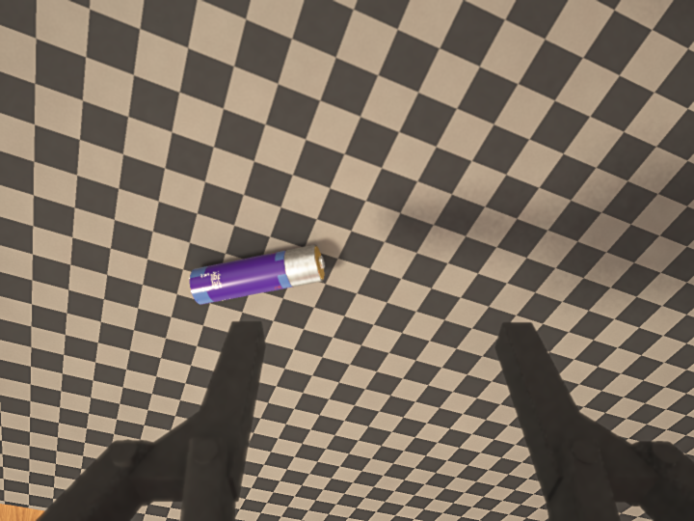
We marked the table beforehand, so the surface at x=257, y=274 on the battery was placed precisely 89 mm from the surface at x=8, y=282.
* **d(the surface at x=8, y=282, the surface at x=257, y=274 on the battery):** 89 mm.
